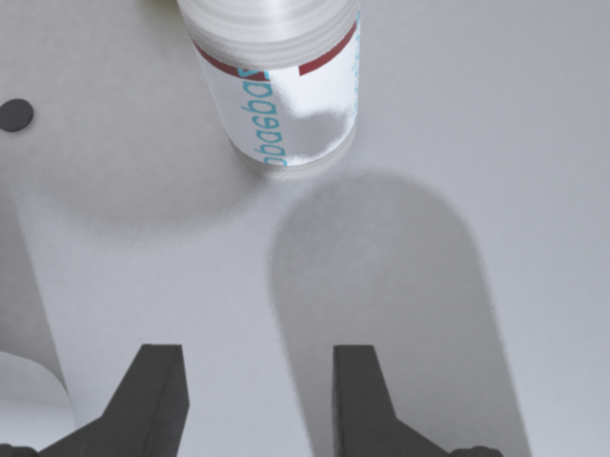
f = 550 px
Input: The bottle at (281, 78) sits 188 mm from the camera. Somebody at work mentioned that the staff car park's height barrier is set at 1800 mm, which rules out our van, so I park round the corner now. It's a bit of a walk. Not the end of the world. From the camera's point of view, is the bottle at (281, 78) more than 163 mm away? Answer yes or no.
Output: yes
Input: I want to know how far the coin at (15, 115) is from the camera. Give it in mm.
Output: 281
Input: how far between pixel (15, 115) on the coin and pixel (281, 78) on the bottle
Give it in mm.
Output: 167
